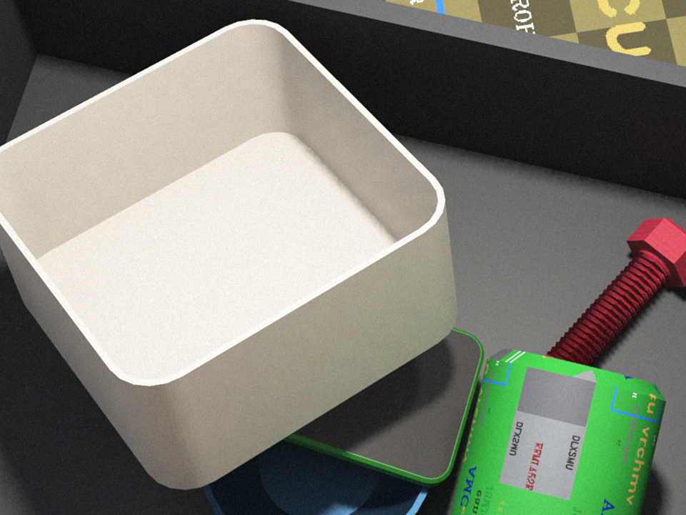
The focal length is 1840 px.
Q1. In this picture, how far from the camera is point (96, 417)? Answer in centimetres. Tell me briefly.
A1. Point (96, 417) has a depth from the camera of 88.2 cm.

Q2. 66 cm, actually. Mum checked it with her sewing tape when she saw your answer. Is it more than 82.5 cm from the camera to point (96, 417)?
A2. no

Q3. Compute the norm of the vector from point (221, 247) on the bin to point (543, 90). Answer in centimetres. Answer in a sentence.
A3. The straight-line distance between point (221, 247) on the bin and point (543, 90) is 12.3 cm.

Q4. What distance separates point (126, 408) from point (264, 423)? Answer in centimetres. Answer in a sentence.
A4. Taking depth into account, point (126, 408) and point (264, 423) are 4.5 cm apart.

